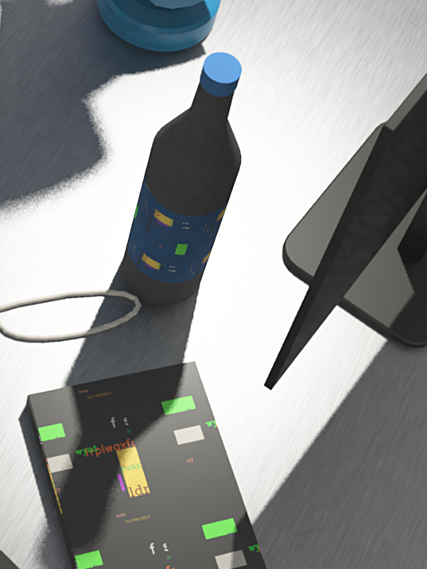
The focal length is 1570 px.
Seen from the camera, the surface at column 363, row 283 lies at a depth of 58 in.
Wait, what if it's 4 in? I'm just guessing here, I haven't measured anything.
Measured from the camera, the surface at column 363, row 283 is 58 in away.
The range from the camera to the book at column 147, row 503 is 51 in.
